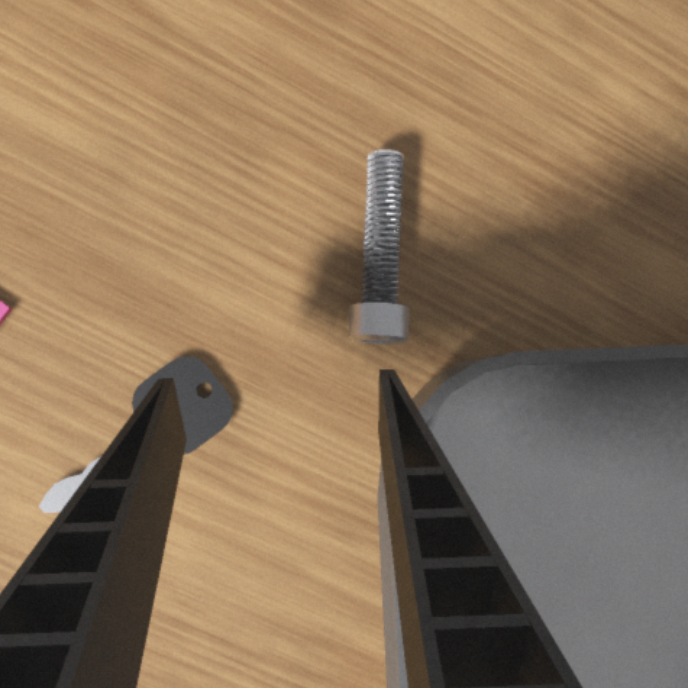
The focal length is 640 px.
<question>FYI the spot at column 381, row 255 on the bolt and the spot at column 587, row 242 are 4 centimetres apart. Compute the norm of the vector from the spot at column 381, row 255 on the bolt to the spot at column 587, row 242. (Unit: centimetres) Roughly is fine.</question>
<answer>4</answer>
